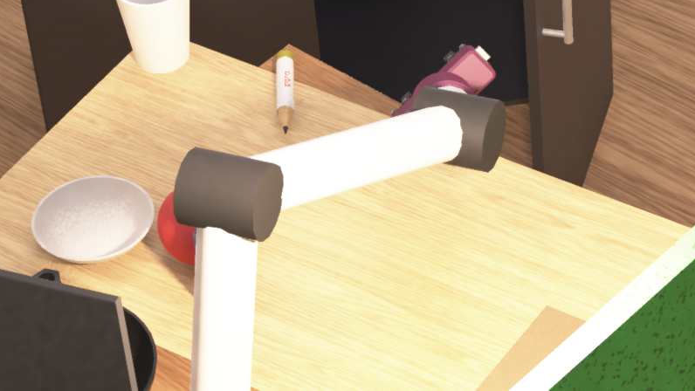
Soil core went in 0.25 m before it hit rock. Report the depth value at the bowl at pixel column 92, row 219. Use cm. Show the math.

Actual span: about 11.7 cm
Endpoints: (31, 219), (153, 219)
Span in pixels = 153 - 31 = 122 px
Focal length: about 2940 px
Distance from the camera = focal length * actual span / span in pixels = 2940 * 11.7 / 122 = 282.0 cm
